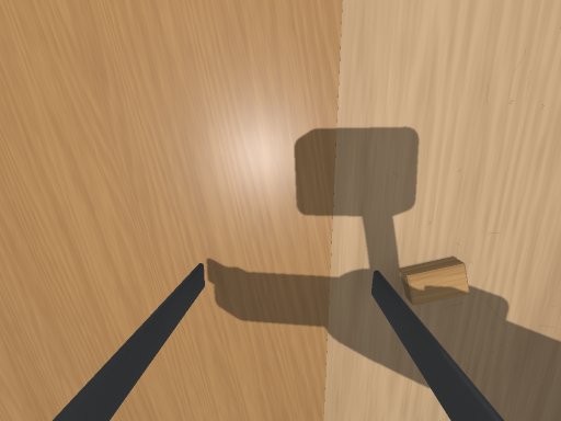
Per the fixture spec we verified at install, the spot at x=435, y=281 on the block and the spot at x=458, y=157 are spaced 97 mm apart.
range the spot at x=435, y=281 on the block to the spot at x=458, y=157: 97 mm
